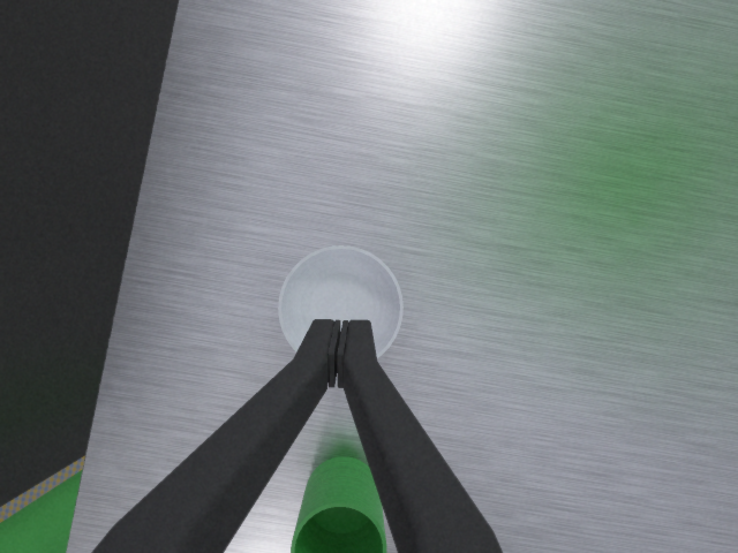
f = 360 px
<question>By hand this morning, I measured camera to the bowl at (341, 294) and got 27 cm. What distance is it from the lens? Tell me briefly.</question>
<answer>From what you told me, 27 cm.</answer>
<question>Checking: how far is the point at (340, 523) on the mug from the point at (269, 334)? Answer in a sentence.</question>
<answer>I get 14.8 cm.</answer>
